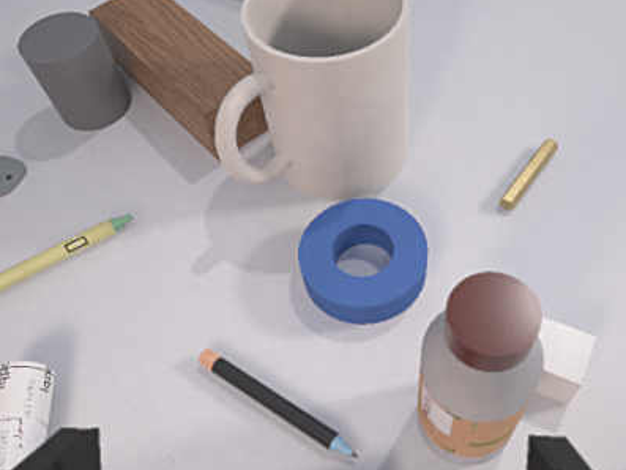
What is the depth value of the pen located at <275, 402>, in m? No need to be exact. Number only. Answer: 0.28
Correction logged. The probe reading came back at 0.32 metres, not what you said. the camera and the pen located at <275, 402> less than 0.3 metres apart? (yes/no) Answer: No.
